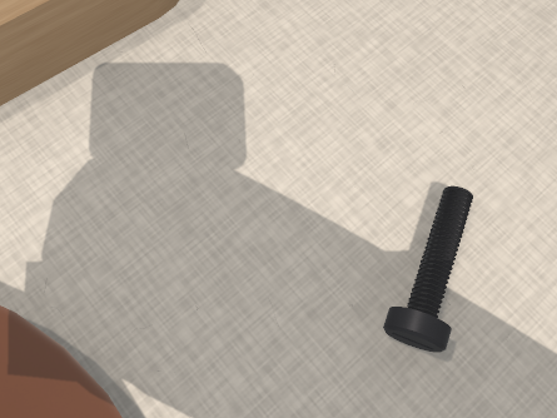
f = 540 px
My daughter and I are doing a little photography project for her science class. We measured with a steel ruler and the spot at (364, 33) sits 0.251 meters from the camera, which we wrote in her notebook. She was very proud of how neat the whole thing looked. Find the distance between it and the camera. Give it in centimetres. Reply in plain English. The distance between the lens and the spot at (364, 33) is 25.1cm.
